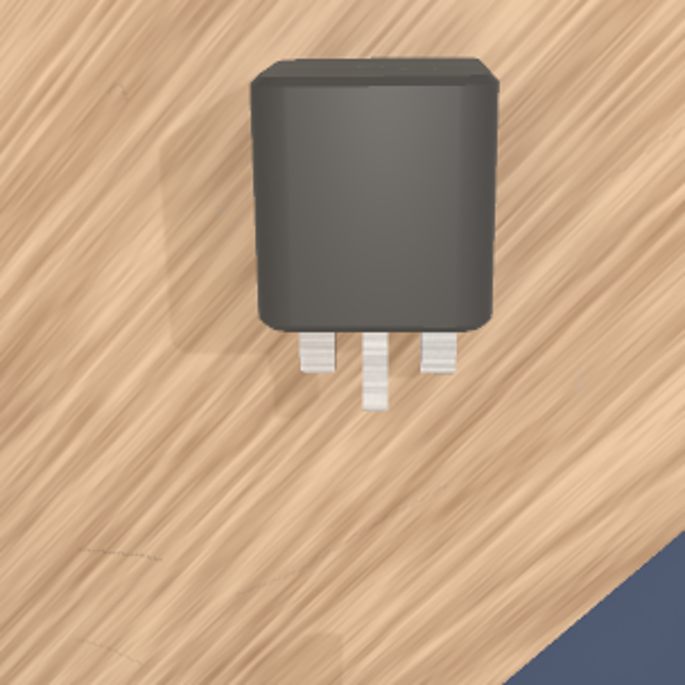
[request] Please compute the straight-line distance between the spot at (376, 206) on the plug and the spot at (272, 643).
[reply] 0.112 meters
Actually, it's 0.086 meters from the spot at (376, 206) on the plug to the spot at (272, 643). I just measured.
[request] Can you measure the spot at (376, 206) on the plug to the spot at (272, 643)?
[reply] 0.086 meters
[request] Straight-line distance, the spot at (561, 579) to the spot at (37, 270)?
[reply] 0.094 meters
